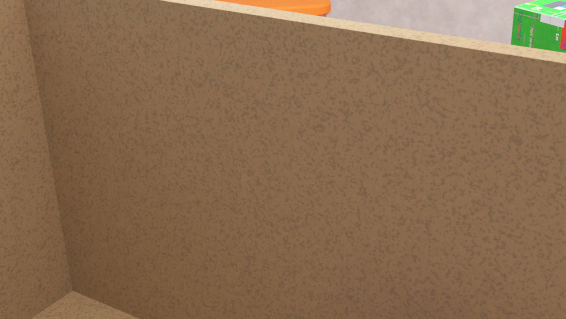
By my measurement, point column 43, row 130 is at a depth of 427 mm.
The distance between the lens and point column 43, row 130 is 427 mm.
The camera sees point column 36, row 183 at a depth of 431 mm.
